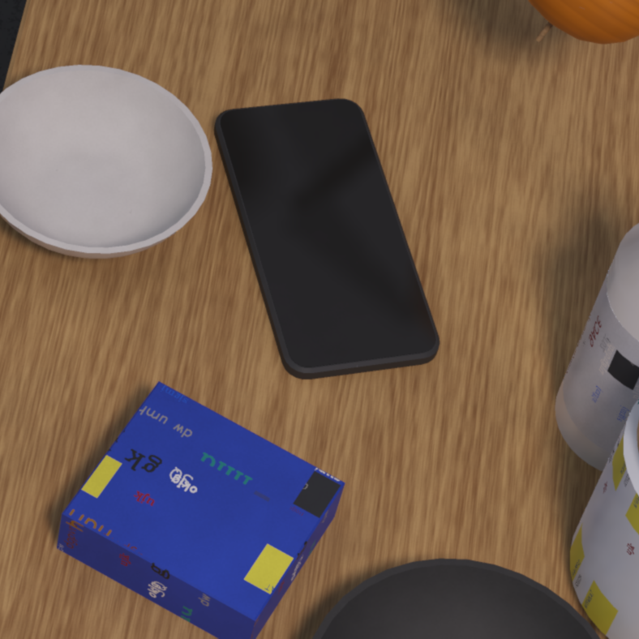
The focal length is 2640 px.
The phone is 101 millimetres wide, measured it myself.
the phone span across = 101 millimetres
